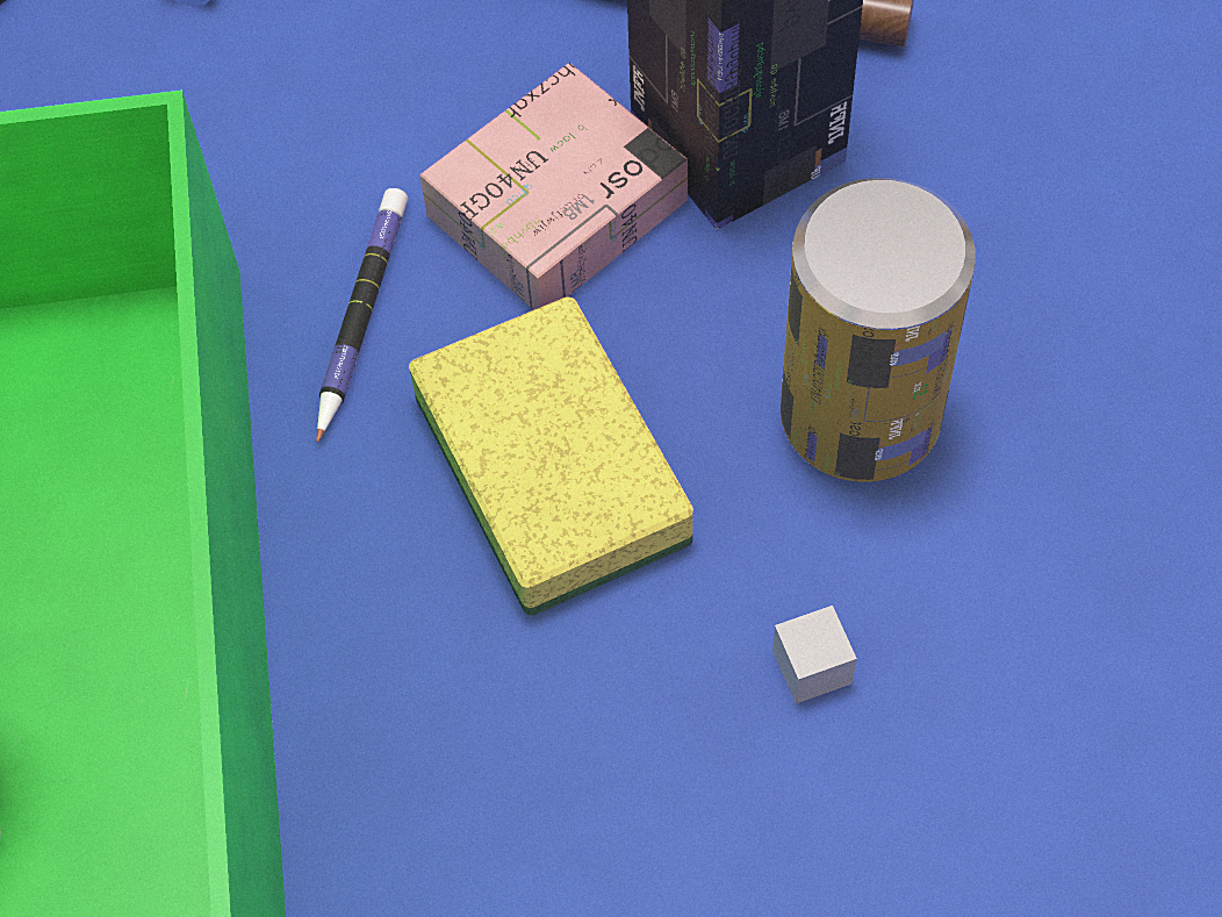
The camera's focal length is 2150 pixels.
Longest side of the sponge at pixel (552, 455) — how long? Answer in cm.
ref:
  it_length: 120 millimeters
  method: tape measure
12
